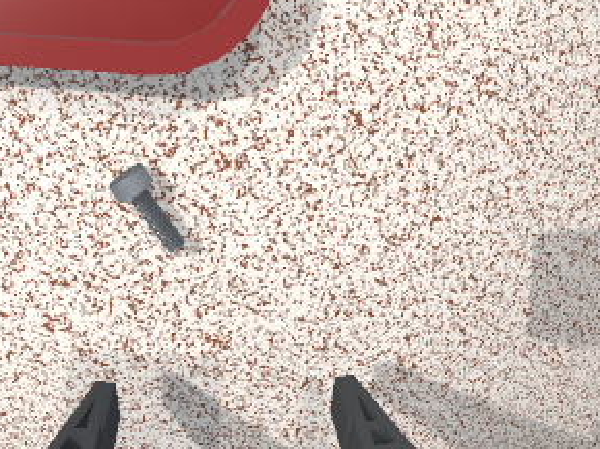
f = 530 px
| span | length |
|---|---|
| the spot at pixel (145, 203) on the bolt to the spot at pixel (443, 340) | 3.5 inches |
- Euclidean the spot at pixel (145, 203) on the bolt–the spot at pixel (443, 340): 3.5 inches
